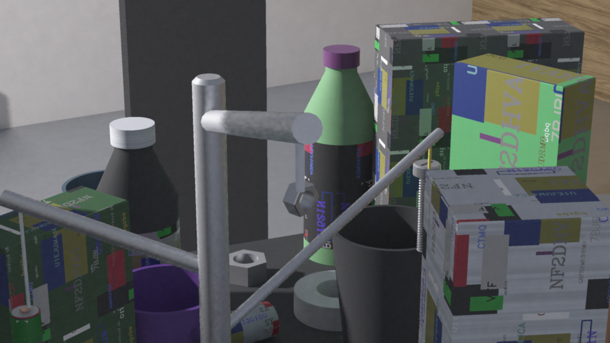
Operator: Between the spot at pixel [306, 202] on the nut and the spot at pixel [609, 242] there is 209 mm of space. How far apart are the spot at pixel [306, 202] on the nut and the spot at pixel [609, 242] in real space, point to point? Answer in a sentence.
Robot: The straight-line distance between the spot at pixel [306, 202] on the nut and the spot at pixel [609, 242] is 209 mm.
